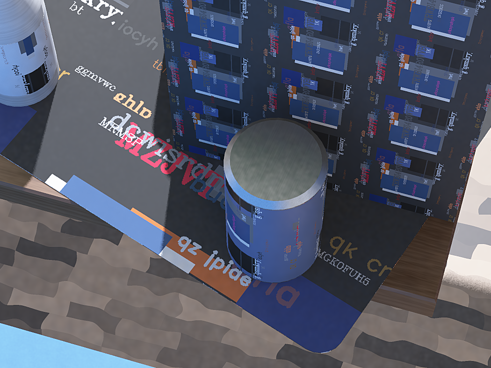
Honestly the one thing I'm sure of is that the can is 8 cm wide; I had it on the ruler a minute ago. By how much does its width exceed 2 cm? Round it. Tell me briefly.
That would be 6 cm.
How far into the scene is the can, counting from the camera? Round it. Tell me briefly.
The camera depth at the can is 108 cm.
